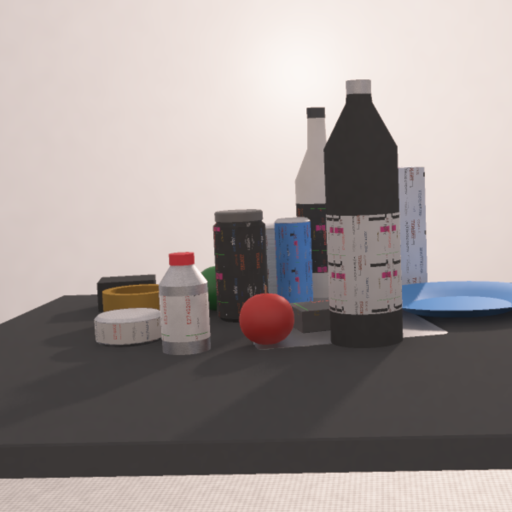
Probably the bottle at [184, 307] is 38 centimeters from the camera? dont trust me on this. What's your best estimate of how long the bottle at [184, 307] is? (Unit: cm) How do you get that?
Depth: about 103.2 cm
Endpoints: (181, 252), (187, 354)
Size in pixels = sqrt((187 - 181)^2 + (354 - 252)^2) = 102 px
Focal length: about 880 px
Actual size = depth * size in pixels / focal length = 103.2 * 102 / 880 = 12.0 cm
